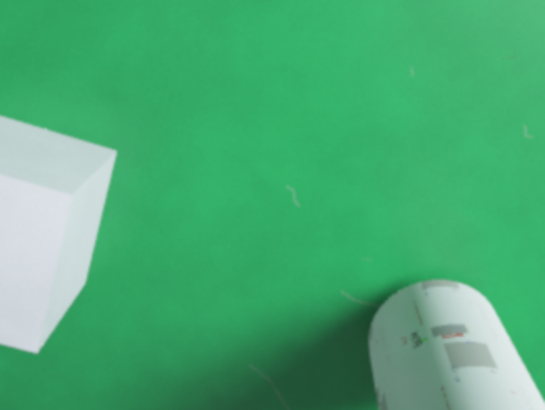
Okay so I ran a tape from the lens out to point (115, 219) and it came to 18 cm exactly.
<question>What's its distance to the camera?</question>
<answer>The camera is 18 cm from point (115, 219).</answer>
